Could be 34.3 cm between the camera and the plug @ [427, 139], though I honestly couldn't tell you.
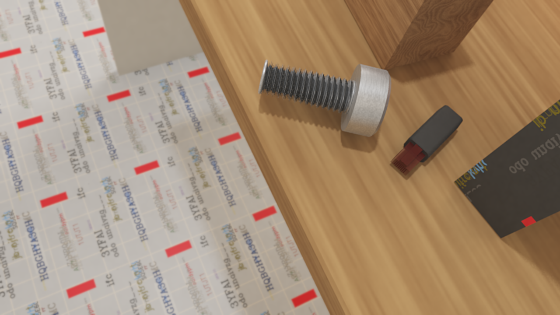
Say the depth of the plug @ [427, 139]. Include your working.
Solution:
Physical size ≈ 1.5 cm
Edge pixels: (416, 130), (436, 149)
Apparent size = √((436 − 416)² + (149 − 130)²) = 28 px
Focal length ≈ 470 px
Distance from the camera = focal length × physical size ÷ apparent size = 470 × 1.5 ÷ 28 = 25.2 cm
